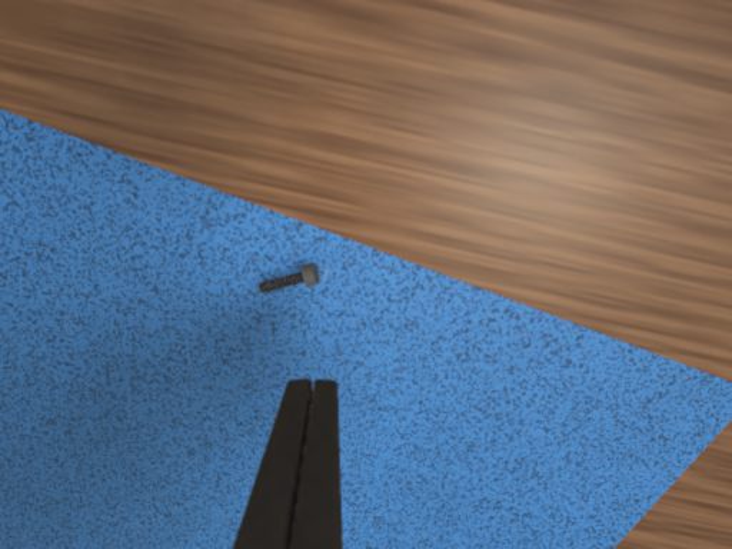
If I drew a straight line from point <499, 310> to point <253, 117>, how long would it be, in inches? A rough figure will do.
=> 4
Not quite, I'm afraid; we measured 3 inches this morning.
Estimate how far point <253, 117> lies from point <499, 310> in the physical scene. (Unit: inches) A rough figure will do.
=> 3
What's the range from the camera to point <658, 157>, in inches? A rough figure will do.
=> 3
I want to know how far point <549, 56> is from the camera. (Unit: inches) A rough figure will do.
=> 3
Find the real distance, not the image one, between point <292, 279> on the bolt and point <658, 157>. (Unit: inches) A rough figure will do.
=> 3
